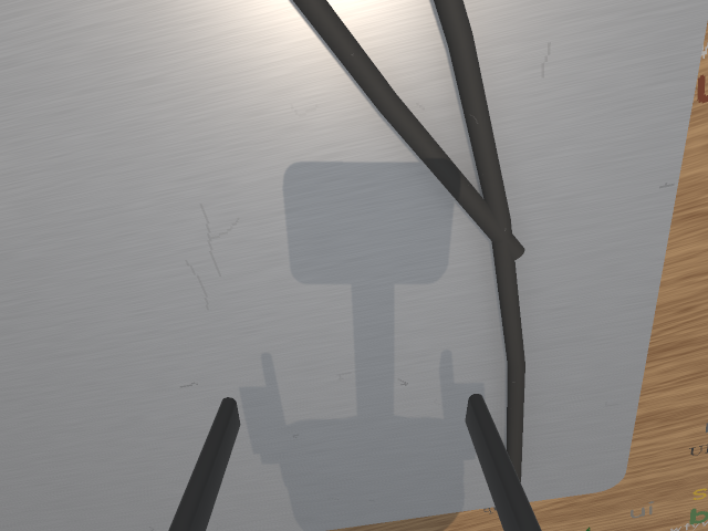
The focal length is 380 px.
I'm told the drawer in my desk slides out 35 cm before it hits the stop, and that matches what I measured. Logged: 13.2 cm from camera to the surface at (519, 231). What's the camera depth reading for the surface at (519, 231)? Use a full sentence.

The surface at (519, 231) is at a depth of 13.2 cm.

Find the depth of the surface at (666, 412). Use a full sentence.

The distance between the lens and the surface at (666, 412) is 17.6 cm.

